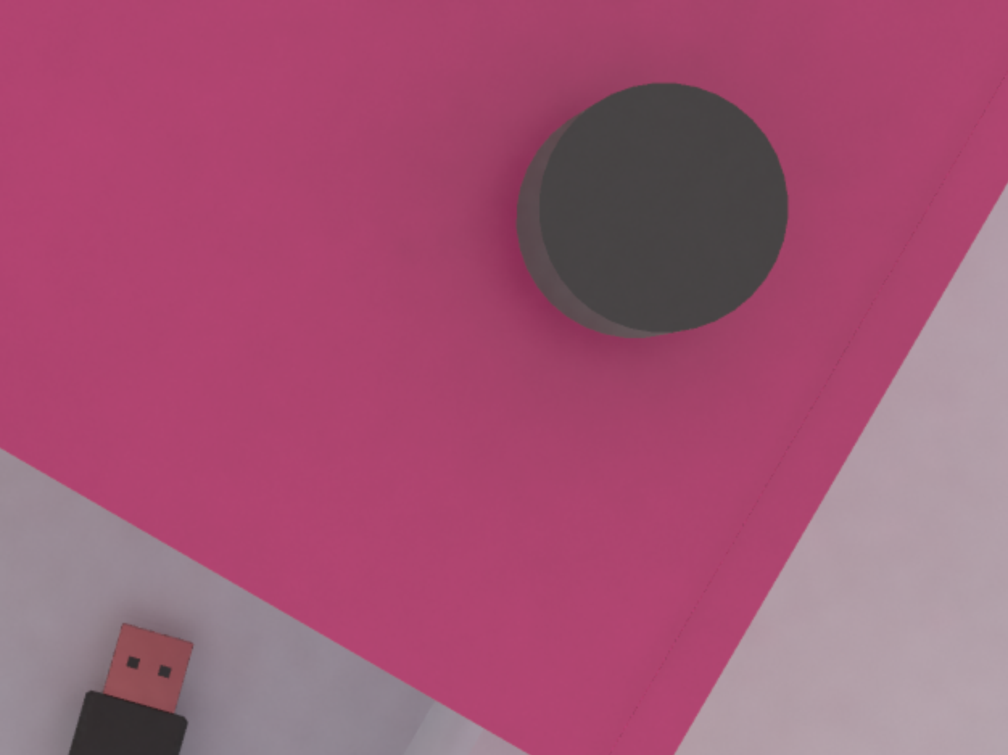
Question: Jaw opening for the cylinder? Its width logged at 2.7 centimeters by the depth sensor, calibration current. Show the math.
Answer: Real size ≈ 2.7 cm (as stated)
Answer: 2.7 cm
